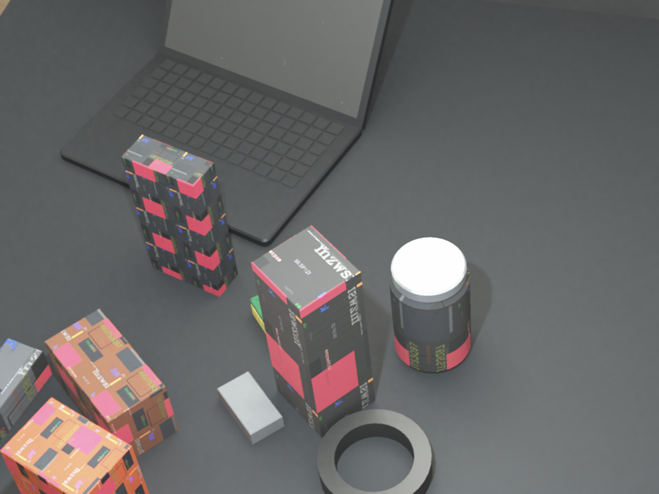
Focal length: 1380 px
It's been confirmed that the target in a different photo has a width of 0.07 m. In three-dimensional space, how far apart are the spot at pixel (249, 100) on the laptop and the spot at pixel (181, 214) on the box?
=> ~0.3 m.
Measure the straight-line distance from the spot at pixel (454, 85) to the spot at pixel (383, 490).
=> ~0.58 m.
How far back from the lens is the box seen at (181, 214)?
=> ~1.4 m.
